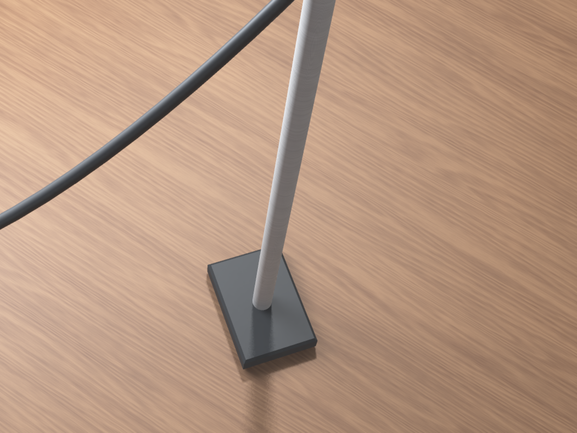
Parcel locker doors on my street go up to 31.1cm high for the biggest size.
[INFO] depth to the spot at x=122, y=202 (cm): 79.6
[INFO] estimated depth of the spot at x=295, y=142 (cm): 54.7
